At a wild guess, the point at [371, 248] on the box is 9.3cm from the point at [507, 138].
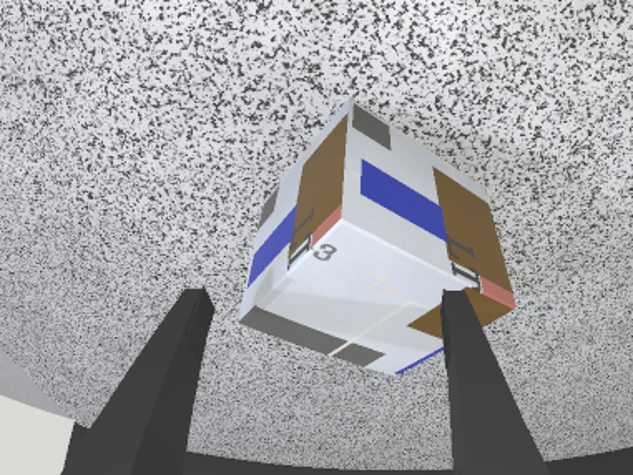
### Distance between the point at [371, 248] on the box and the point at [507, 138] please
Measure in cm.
About 8.6cm

